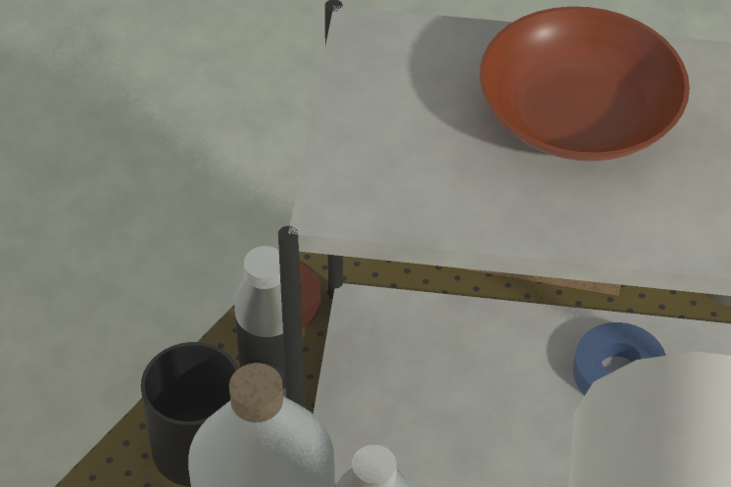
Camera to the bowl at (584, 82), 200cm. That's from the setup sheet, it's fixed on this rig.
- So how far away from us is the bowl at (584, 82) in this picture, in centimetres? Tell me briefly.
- It's 200cm away.
